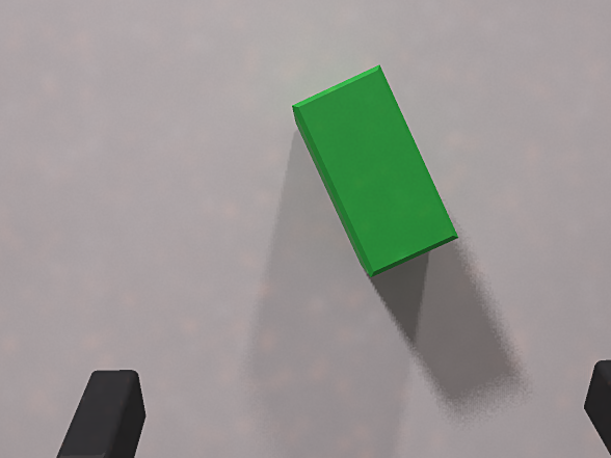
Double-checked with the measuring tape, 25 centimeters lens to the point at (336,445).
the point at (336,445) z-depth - 25 centimeters
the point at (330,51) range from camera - 24 centimeters
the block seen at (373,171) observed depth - 20 centimeters
